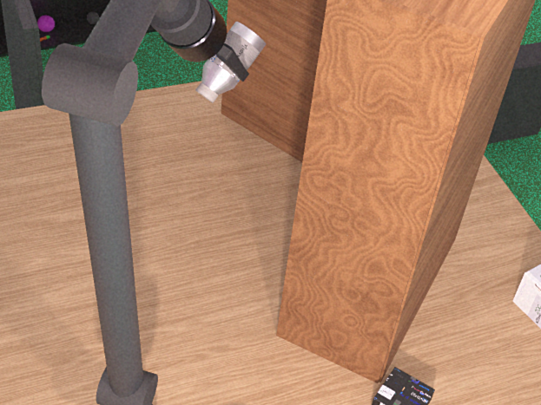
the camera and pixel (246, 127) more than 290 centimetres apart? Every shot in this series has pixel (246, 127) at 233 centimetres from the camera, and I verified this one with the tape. no
